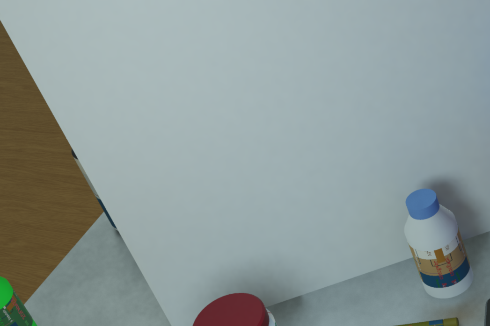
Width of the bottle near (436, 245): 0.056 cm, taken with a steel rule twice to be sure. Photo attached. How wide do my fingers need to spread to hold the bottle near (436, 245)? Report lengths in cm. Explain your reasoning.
0.056 cm can't be right, so I'll go by the picture.
Depth: about 111.9 cm
Endpoints: (411, 251), (460, 234)
Size in the image = sqrt((460 - 411)^2 + (251 - 234)^2) = 52 px
Focal length: about 1170 px
True size = depth * size in the image / focal length = 111.9 * 52 / 1170 = 5.0 cm
